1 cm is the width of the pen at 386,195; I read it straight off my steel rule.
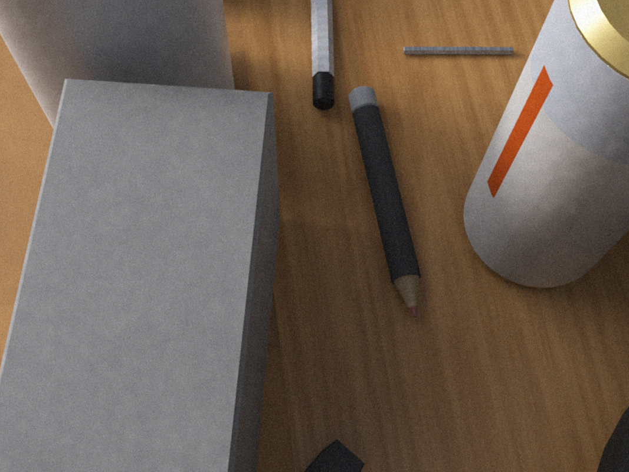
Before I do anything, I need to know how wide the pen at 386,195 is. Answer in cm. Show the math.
True span ~ 1.0 cm (given)
There's nothing to calculate: the width is 1.0 cm.
